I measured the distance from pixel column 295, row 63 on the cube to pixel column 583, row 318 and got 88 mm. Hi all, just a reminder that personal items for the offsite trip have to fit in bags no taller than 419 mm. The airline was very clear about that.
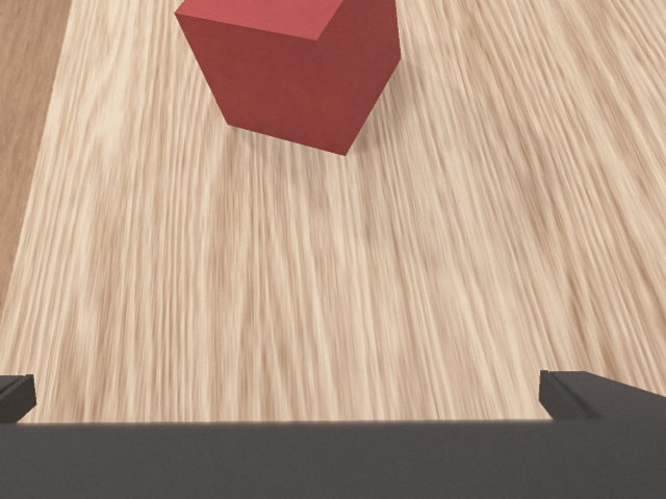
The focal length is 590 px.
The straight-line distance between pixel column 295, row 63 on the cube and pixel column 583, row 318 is 88 mm.
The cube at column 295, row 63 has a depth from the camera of 141 mm.
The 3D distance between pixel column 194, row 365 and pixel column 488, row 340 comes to 68 mm.
